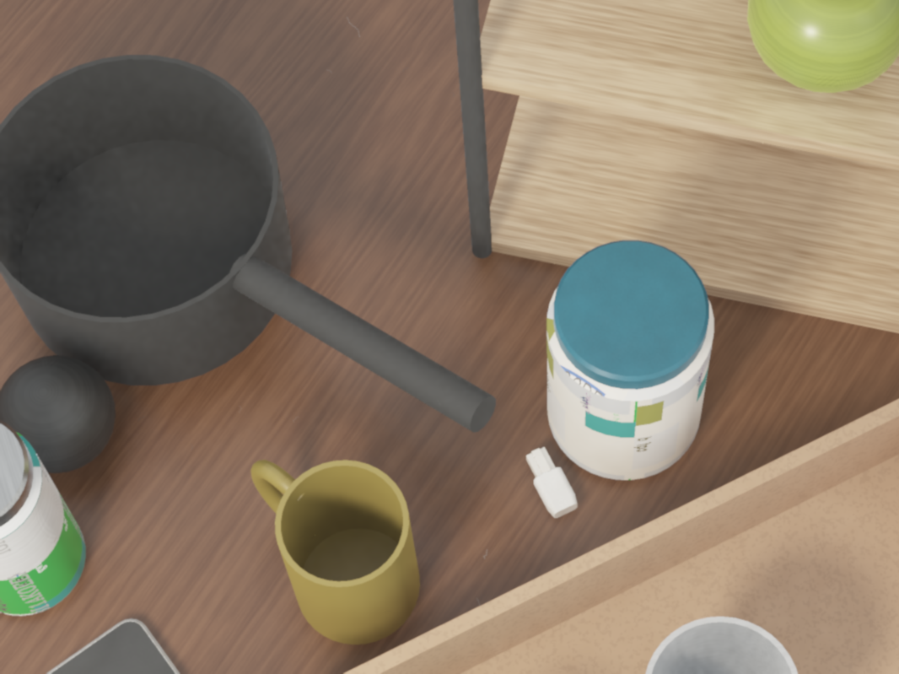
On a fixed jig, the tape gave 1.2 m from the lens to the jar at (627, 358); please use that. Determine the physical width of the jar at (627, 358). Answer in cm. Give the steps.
Depth = 120.0 cm, as given
Endpoints: (547, 359), (708, 359)
Size in pixels = 708 - 547 = 161 px
Focal length: about 2250 px
Real size = depth * size in pixels / focal length = 120.0 * 161 / 2250 = 8.6 cm
